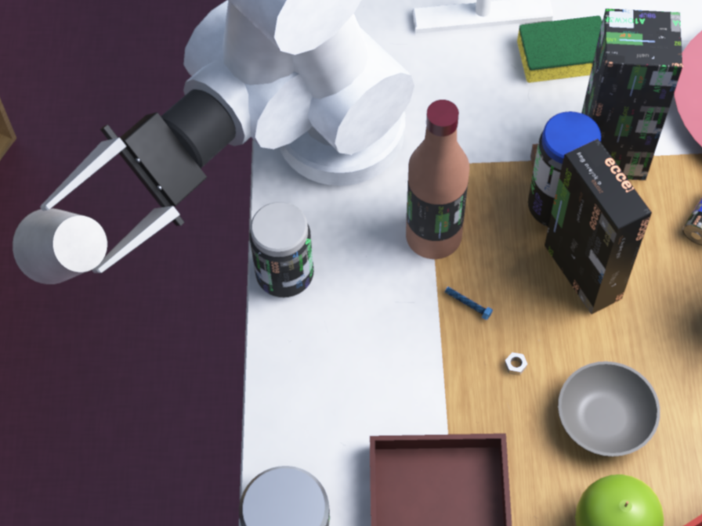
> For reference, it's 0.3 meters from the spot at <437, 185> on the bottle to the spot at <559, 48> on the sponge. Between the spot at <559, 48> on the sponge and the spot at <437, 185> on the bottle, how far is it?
0.3 meters.
